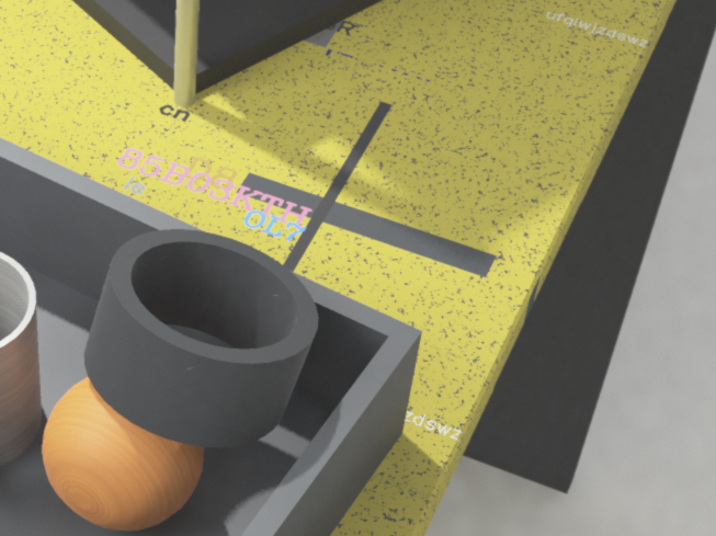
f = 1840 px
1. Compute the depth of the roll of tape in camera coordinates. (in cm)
77.6 cm.
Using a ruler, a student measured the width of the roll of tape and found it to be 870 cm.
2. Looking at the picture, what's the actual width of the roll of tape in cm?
870 cm can't be right. It looks like about 9.2 cm.
